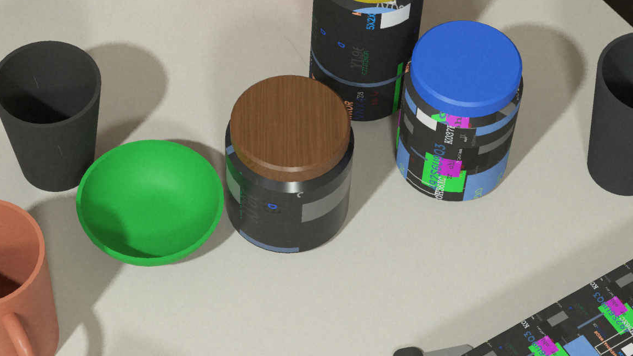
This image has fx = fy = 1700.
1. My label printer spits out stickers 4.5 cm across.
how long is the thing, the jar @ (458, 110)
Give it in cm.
12.4
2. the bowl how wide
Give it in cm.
9.5
